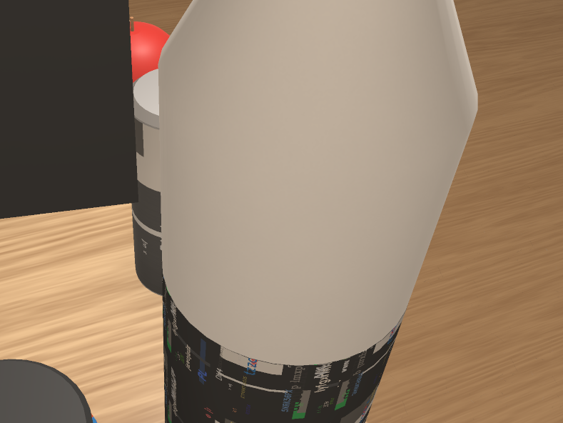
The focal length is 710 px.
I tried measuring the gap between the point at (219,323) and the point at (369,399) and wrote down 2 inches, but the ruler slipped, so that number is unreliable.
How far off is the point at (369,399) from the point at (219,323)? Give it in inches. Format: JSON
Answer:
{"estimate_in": 3.2}
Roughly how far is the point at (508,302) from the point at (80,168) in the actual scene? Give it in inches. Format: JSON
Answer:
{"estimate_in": 42.5}
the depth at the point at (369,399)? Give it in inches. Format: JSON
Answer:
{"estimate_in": 10.5}
